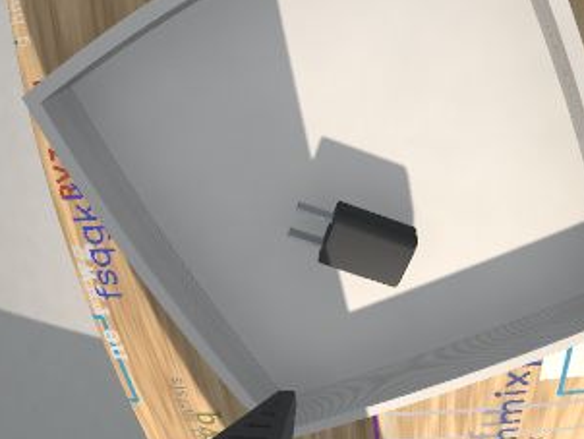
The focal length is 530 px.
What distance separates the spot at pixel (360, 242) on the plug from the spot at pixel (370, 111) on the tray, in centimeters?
About 5.2 cm.
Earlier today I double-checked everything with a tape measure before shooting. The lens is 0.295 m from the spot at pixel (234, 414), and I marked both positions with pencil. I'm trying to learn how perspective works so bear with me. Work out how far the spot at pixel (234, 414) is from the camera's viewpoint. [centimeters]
29.5 cm.
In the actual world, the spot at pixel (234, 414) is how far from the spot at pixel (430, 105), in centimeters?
About 20.6 cm.
